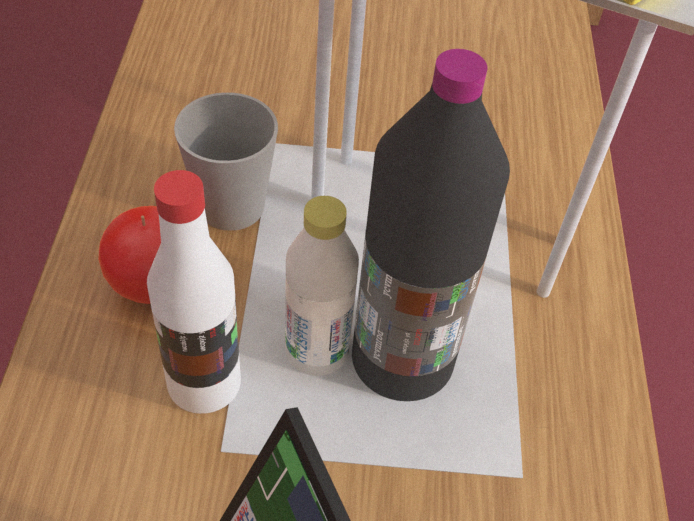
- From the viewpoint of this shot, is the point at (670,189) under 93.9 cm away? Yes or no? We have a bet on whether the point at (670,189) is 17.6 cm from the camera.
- no
